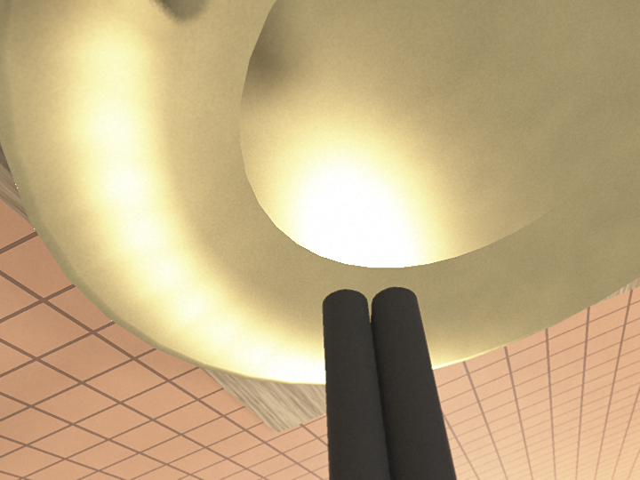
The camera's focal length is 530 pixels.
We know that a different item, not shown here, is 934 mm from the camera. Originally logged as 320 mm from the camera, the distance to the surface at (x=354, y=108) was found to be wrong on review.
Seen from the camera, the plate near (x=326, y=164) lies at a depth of 157 mm.
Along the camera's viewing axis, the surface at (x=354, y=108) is 145 mm out.
